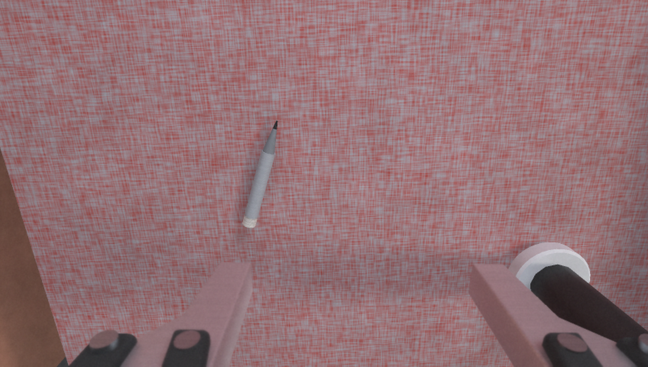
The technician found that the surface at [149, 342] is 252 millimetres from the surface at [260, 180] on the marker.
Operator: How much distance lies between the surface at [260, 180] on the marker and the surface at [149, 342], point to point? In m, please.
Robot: 0.252 m
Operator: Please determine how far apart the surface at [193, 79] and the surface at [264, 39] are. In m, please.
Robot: 0.066 m
